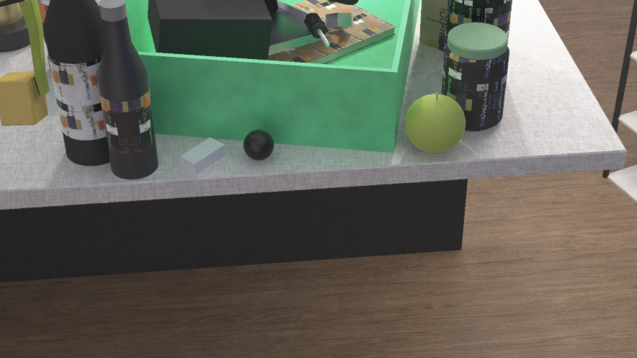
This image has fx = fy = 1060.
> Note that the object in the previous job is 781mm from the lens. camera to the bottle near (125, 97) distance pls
1253mm
